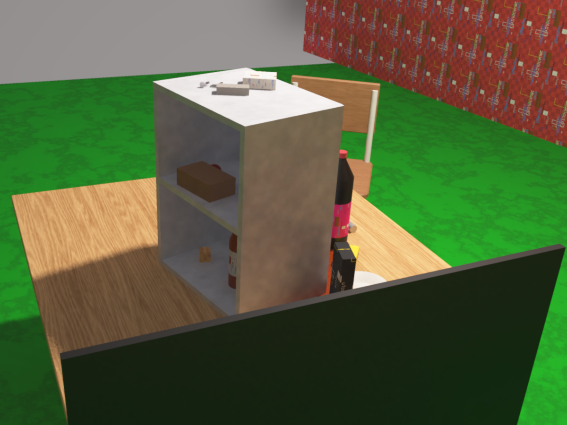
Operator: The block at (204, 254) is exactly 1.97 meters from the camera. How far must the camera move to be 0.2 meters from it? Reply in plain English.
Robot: Going by the figure you gave, it's 1.77 meters.
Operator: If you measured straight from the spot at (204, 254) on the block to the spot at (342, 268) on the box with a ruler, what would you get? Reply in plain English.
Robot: Straight line: 0.45 meters.
